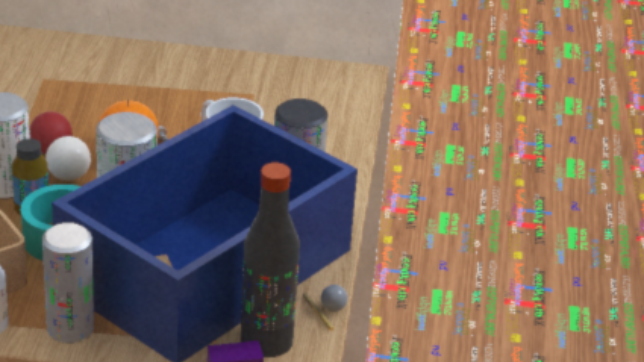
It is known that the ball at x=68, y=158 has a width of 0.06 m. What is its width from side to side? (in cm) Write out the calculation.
Real size = 6.0 cm (as stated)
Answer: 6.0 cm
